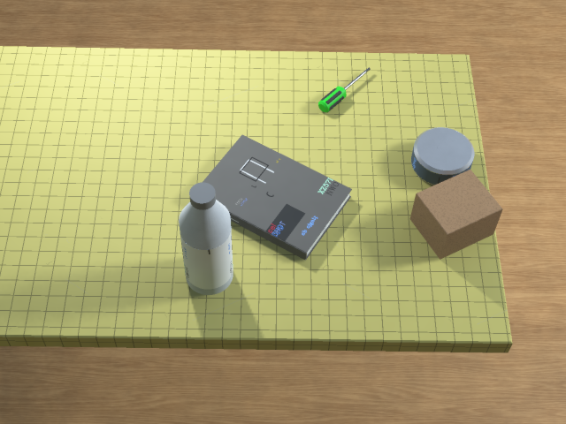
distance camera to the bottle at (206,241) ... 43.3 inches
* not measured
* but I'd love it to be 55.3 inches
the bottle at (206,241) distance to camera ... 43.3 inches
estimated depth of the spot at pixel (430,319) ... 46.8 inches
